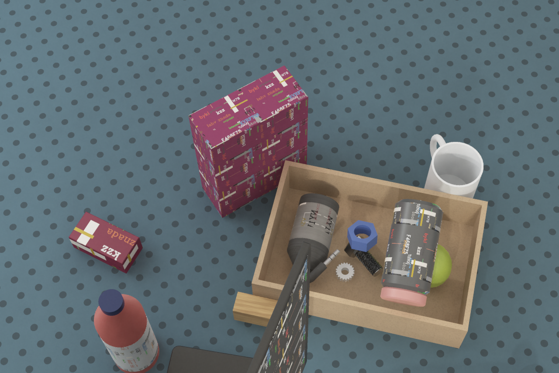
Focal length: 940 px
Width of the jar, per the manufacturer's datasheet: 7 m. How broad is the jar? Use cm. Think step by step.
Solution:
7 m can't be right, so I'll go by the picture.
Depth ≈ 126.8 cm
Edge pixels: (387, 247), (435, 256)
Size in pixels = √((435 − 387)² + (256 − 247)²) = 49 px
True size = depth × size in pixels ÷ focal length = 126.8 × 49 ÷ 940 = 6.6 cm
